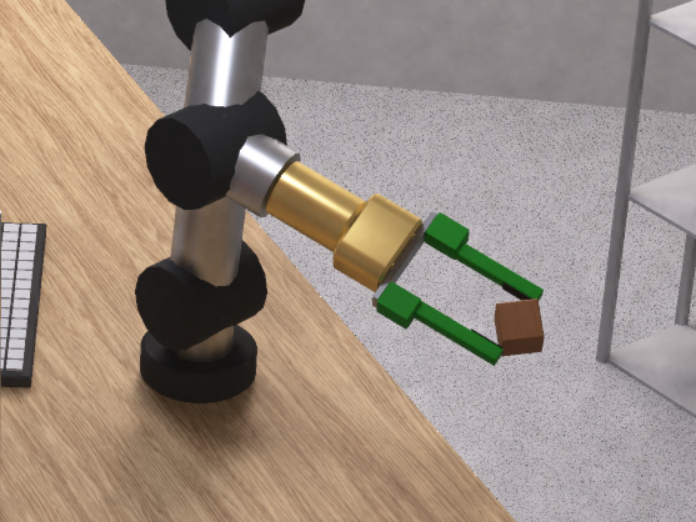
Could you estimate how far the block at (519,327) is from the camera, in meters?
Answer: 2.85m
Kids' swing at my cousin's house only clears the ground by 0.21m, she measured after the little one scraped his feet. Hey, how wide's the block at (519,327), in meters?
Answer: 0.04m
